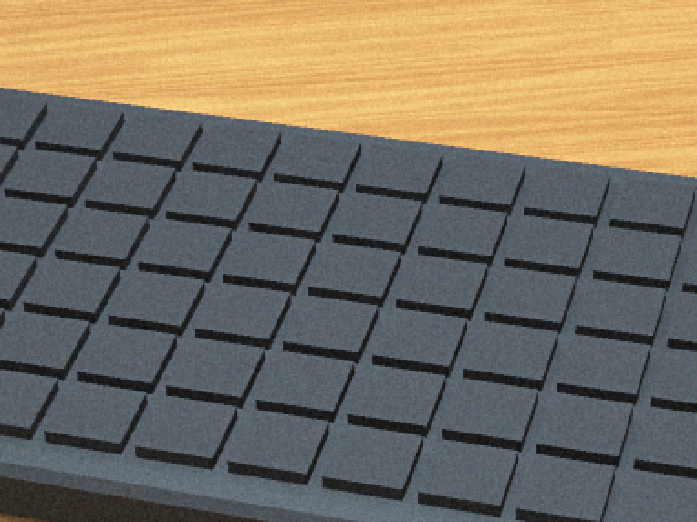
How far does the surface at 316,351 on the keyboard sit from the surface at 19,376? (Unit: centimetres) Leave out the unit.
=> 6.1
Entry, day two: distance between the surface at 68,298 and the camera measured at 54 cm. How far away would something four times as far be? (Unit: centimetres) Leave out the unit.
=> 216
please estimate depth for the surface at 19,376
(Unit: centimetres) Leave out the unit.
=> 52
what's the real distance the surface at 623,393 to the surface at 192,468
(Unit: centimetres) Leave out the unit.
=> 8.6
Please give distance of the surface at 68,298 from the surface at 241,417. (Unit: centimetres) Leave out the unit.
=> 5.2
